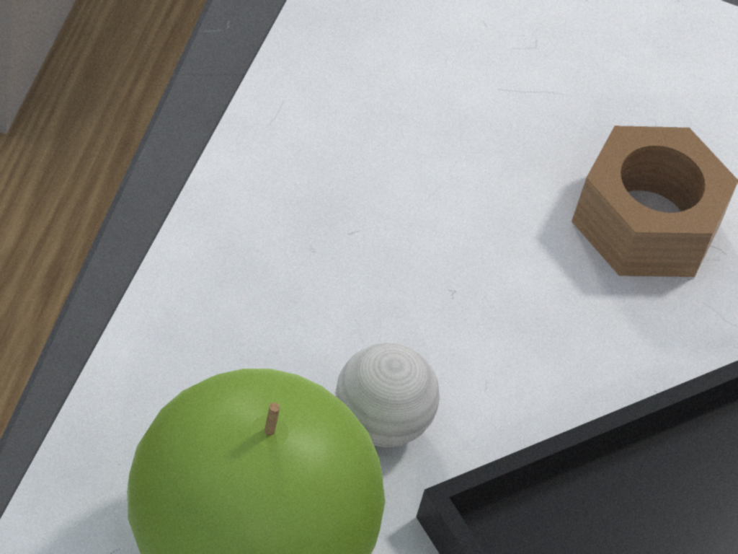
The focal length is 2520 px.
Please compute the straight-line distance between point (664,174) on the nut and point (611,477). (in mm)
Around 103 mm.
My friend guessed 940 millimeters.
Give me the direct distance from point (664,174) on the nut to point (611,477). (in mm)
Estimated: 103 mm.
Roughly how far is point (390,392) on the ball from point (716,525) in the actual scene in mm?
Around 94 mm, point to point.
